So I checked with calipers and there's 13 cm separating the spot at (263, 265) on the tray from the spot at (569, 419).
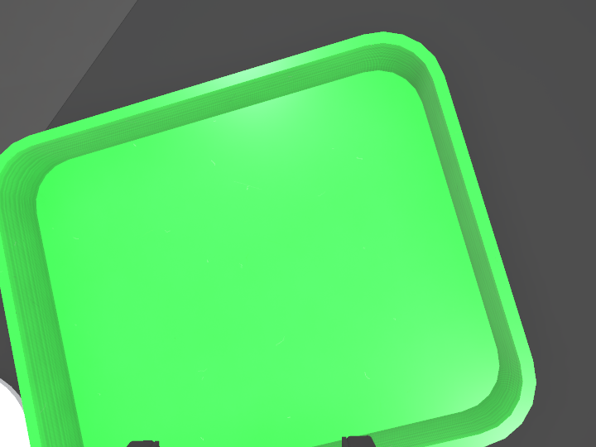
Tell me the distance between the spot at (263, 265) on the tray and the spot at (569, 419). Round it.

The answer is 13 cm.

